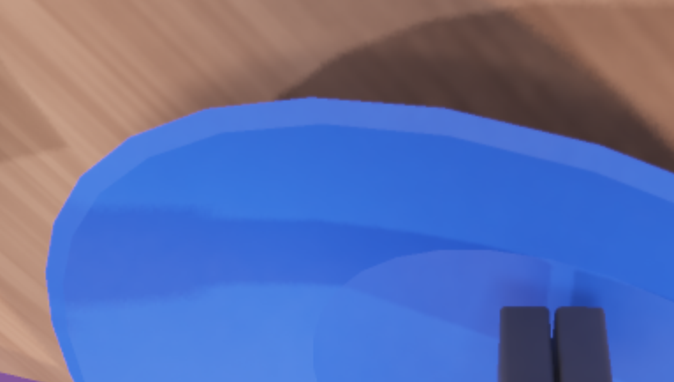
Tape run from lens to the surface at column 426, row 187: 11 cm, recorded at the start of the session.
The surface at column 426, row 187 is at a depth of 11 cm.
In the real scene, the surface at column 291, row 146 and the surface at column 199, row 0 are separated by 3.3 cm, point to point.
